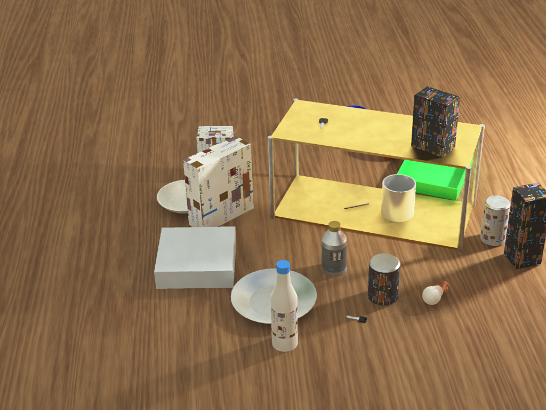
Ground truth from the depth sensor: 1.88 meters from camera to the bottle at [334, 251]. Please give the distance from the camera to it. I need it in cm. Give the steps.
Distance ≈ 188.0 cm, as given
There's nothing to calculate: the depth is 188.0 cm.
